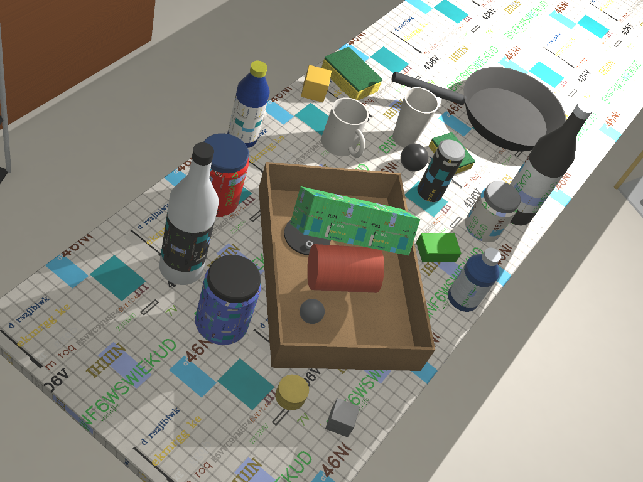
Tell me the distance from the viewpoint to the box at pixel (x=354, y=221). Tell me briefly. 1.42 m.
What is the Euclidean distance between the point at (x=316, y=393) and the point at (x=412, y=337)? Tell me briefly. About 0.21 m.
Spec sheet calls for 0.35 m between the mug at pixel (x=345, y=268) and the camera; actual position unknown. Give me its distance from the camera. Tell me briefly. 1.42 m from the camera.
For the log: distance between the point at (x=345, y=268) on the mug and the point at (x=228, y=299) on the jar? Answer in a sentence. It comes to 0.23 m.
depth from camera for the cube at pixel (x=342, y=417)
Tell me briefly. Depth: 1.32 m.
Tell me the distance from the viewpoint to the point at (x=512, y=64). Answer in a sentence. Its depth is about 2.02 m.
